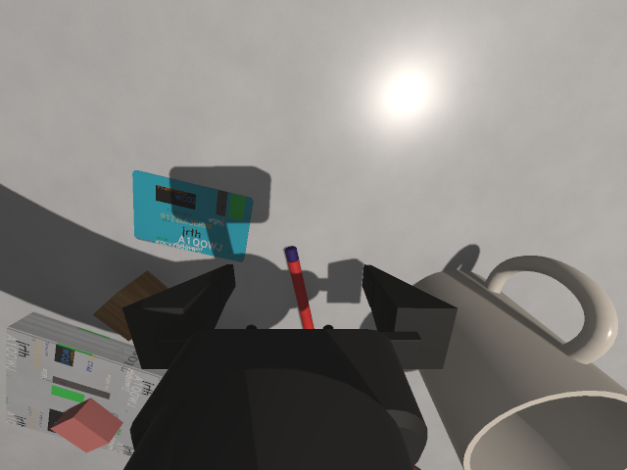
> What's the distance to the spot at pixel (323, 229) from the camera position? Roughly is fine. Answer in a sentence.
Along the camera's viewing axis, the spot at pixel (323, 229) is 7 inches out.
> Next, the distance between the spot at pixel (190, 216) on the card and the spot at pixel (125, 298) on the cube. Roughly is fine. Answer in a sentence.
The vector from the spot at pixel (190, 216) on the card to the spot at pixel (125, 298) on the cube has a length of 3 inches.
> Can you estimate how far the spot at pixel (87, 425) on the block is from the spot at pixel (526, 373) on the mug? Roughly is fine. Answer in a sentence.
Going straight from the spot at pixel (526, 373) on the mug to the spot at pixel (87, 425) on the block covers 13 inches.
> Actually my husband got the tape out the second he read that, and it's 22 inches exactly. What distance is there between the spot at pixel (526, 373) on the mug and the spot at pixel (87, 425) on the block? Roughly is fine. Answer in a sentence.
The Euclidean distance from the spot at pixel (526, 373) on the mug to the spot at pixel (87, 425) on the block measures 22 inches.
